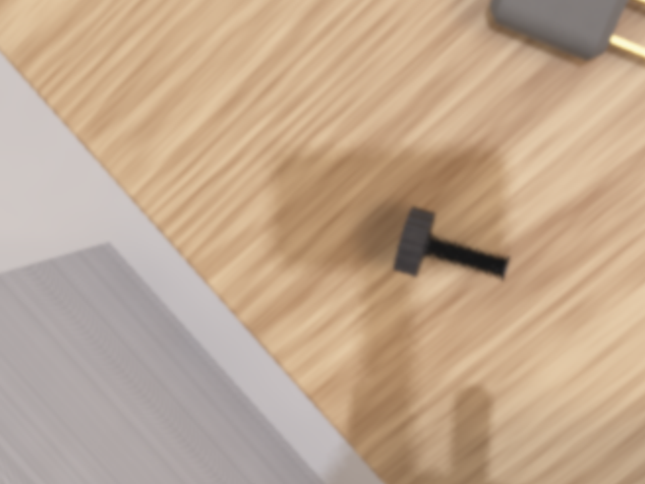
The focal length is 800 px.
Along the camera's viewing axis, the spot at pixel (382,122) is 9.1 inches out.
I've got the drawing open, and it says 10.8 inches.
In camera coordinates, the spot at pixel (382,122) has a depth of 10.8 inches.
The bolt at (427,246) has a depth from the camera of 10.3 inches.
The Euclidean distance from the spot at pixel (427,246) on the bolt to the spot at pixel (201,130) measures 3.6 inches.
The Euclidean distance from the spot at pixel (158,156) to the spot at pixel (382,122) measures 3.2 inches.
